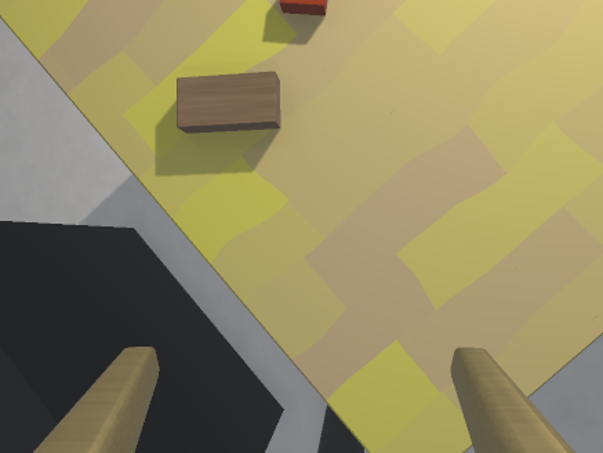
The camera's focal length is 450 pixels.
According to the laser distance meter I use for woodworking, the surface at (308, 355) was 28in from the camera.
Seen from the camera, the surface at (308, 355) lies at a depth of 28in.
